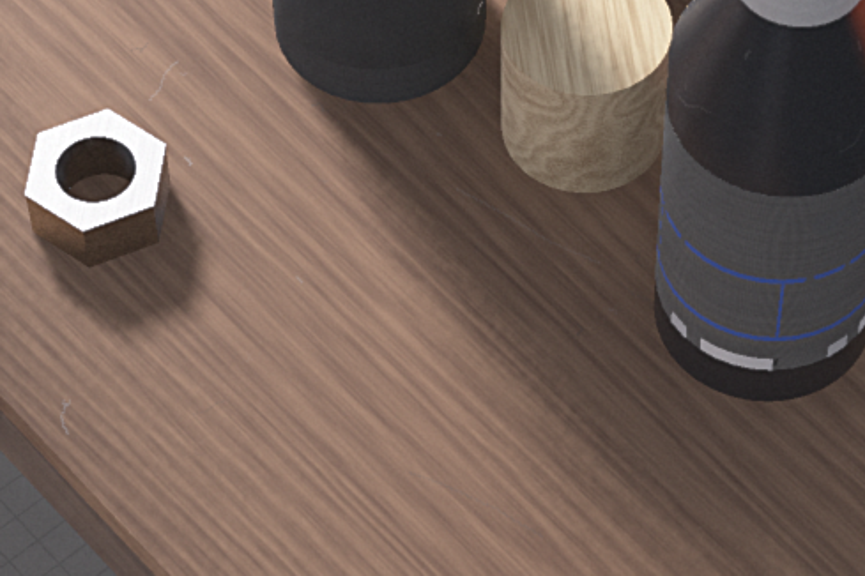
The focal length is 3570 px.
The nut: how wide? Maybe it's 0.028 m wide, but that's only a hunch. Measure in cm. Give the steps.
Depth ≈ 88.9 cm
Opposite edges: (28, 213), (166, 164)
Apparent size = √((166 - 28)² + (213 - 164)²) = 146 px
Real size = depth · apparent size / focal length = 88.9 · 146 / 3570 = 3.6 cm
